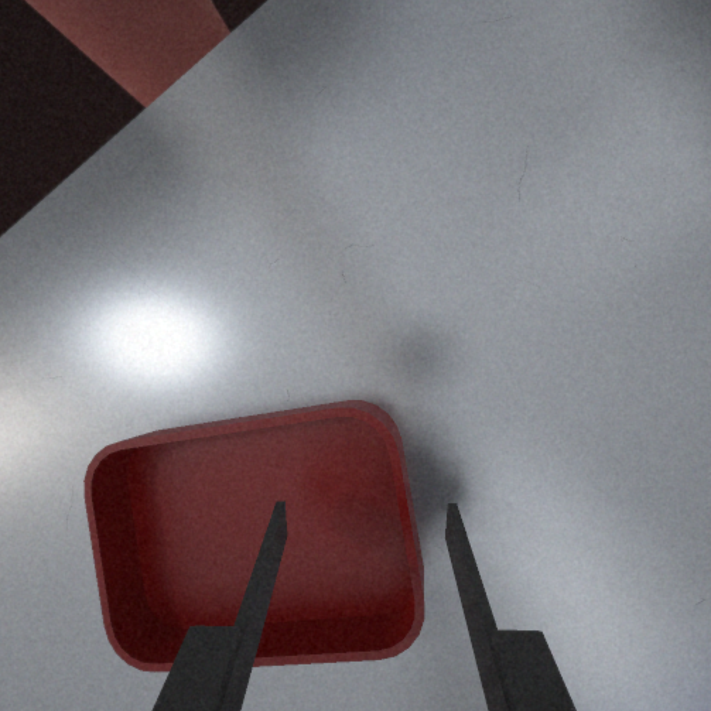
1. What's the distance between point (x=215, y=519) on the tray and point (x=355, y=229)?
The distance is about 0.154 metres.
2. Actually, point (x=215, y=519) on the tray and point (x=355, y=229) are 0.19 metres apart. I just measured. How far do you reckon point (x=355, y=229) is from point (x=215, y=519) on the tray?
I get 0.19 metres.
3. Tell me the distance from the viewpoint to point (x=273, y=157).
0.227 metres.
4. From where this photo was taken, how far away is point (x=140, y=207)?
0.242 metres from the camera.
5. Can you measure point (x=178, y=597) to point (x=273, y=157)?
Straight line: 0.271 metres.
